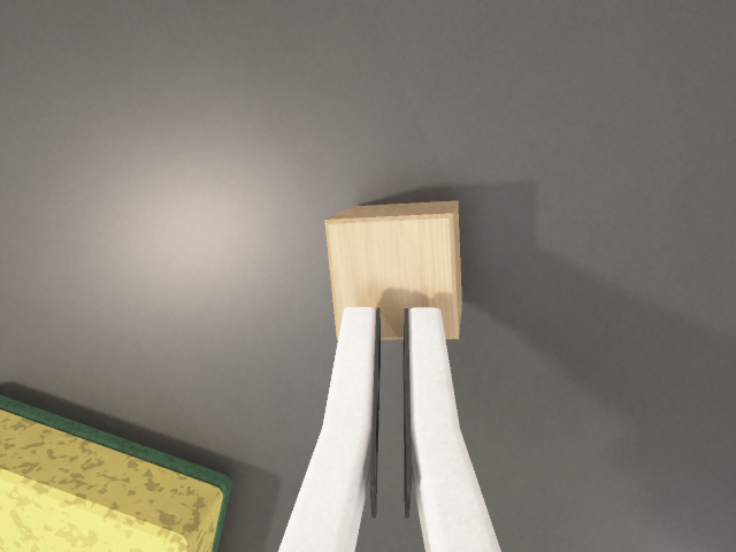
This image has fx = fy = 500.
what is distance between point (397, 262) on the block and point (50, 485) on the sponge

140 millimetres

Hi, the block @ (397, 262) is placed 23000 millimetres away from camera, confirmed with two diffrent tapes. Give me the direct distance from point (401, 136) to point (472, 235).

37 millimetres

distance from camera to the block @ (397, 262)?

It looks closer to 126 millimetres, so I'd double-check that 23000 millimetres.

